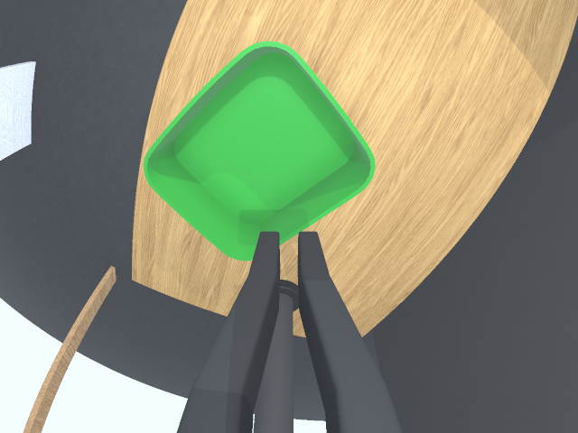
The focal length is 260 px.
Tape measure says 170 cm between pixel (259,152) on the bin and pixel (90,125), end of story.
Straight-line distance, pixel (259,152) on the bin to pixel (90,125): 170 cm.
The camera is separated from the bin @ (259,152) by 44.4 cm.
